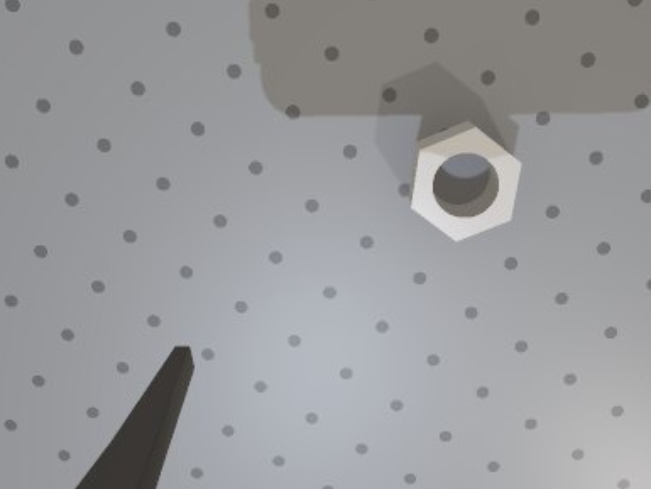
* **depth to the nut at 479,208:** 20.8 centimeters
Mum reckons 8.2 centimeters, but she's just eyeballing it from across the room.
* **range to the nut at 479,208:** 20.8 centimeters
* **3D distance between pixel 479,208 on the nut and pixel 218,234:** 9 centimeters
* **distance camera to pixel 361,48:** 20.6 centimeters
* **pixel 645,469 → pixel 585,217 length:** 10.5 centimeters
